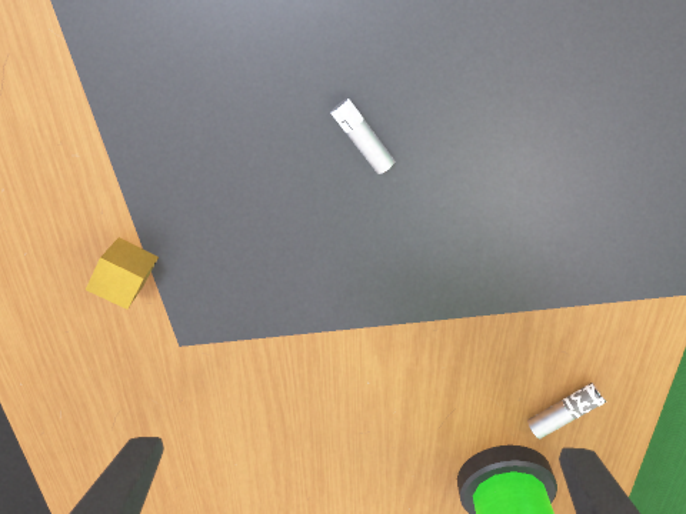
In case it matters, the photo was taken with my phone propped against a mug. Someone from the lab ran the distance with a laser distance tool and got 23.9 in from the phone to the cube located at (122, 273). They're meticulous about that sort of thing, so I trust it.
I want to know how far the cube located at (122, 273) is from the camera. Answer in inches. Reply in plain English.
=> Using the given value, 23.9 in.
